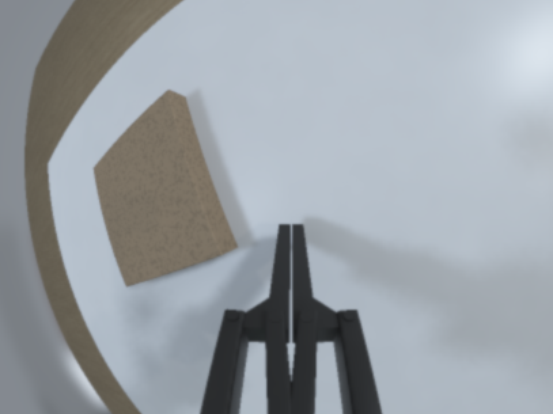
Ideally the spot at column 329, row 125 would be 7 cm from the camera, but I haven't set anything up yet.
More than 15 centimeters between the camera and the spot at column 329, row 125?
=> no
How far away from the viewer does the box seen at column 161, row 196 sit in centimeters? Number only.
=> 14.6
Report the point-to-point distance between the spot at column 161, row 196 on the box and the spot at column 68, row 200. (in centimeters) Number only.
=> 25.1
